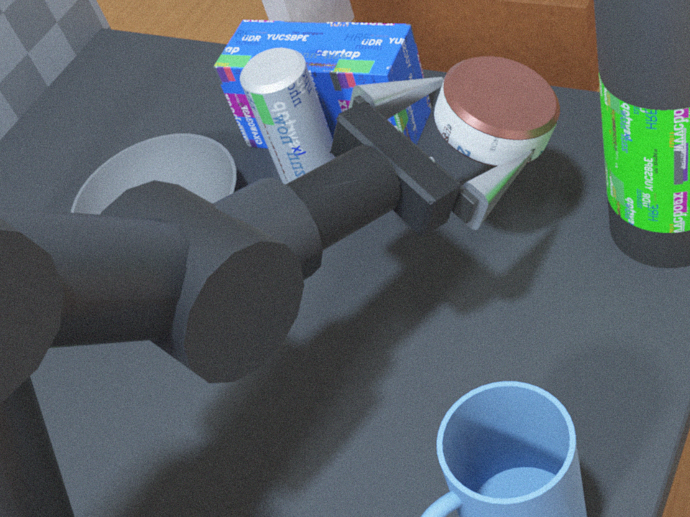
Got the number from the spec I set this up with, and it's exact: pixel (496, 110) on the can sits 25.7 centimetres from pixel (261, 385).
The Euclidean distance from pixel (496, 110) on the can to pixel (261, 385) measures 25.7 centimetres.
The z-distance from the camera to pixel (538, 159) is 79.2 centimetres.
